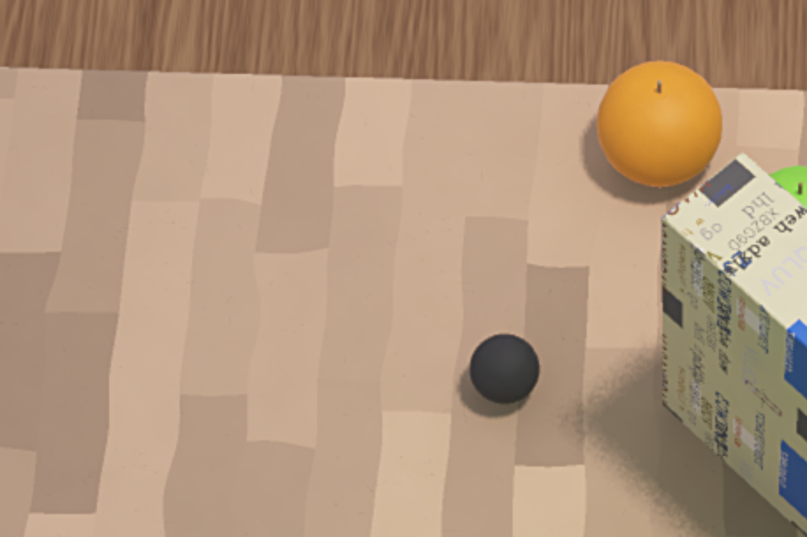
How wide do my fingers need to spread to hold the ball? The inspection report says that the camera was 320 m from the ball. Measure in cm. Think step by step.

320 m can't be right, so I'll go by the picture.
Depth ≈ 217.1 cm
Endpoints: (469, 367), (538, 367)
Size in pixels = 538 - 469 = 69 px
Focal length ≈ 3870 px
Actual size = depth * size in pixels / focal length = 217.1 * 69 / 3870 = 3.9 cm
